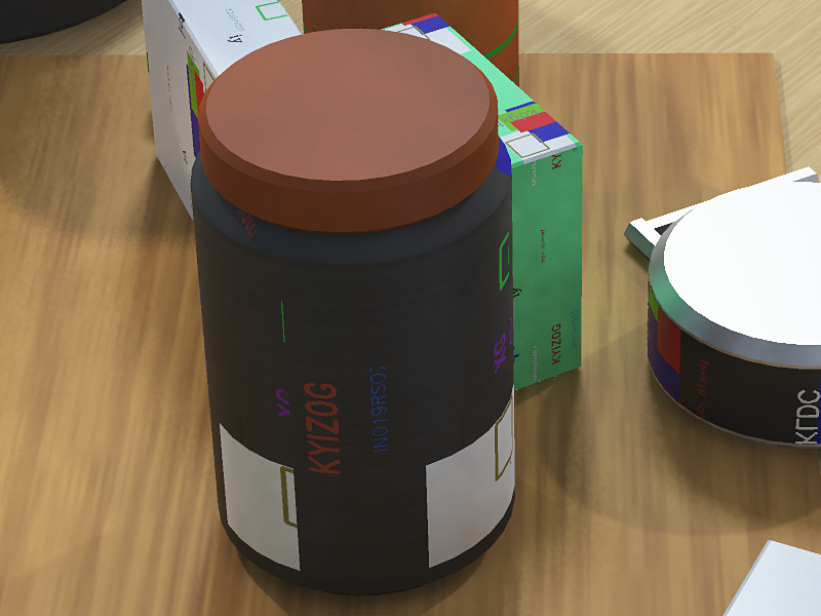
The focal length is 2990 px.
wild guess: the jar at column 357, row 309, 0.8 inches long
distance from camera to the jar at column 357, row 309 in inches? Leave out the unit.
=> 27.6
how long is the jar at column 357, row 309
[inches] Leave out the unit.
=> 5.6
